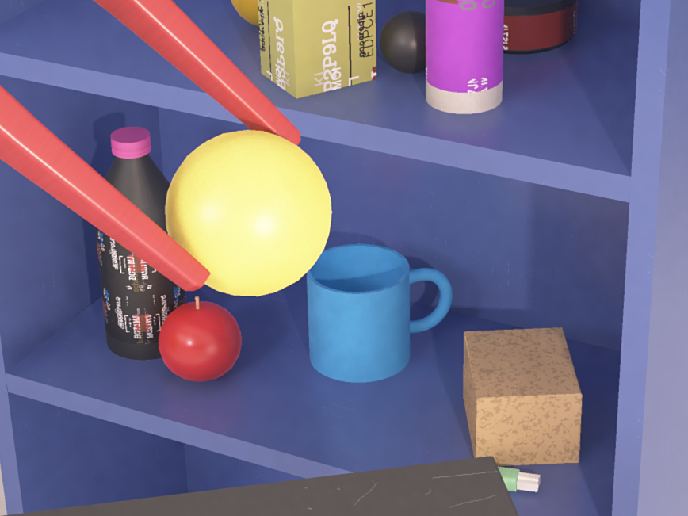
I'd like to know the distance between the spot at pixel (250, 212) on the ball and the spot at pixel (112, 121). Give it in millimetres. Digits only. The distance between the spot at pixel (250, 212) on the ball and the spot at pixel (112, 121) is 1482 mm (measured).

1482

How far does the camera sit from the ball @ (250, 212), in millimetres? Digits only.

619

